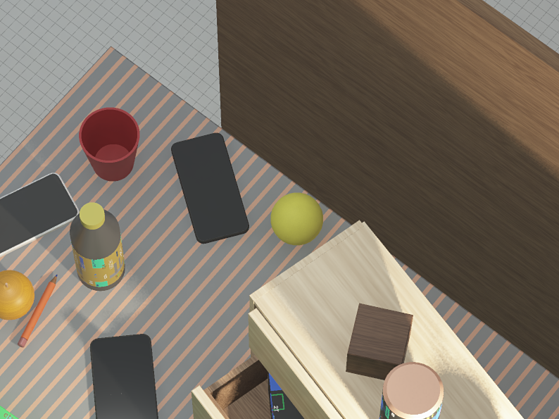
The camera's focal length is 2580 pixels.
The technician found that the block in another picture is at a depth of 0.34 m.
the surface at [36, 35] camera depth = 4.16 m.
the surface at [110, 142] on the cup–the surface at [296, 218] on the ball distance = 0.28 m.
